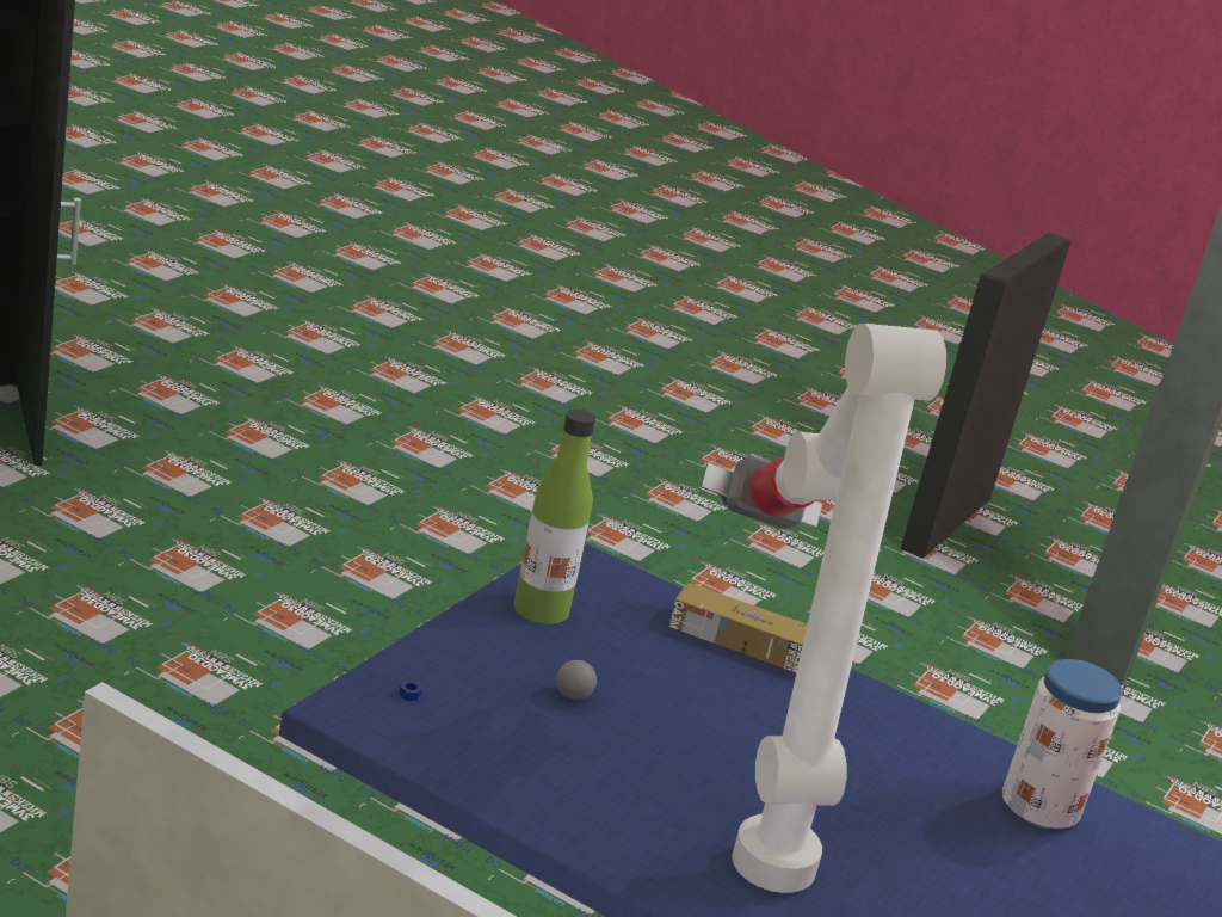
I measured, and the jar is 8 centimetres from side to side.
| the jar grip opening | 8 centimetres |
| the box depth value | 218 centimetres |
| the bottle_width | 6 centimetres |
